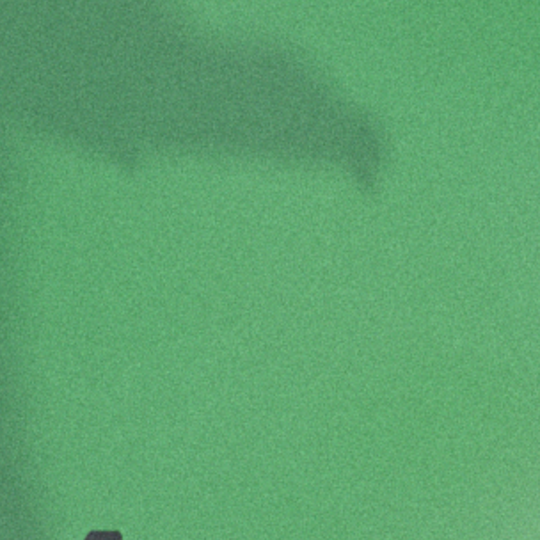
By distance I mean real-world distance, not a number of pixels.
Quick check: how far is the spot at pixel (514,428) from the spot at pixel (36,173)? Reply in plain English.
Just about 26.3cm.
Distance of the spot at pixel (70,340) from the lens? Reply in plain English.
That's 31.1cm.
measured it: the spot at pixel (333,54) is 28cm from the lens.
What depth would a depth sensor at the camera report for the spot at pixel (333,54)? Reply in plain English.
The camera is 28cm from the spot at pixel (333,54).
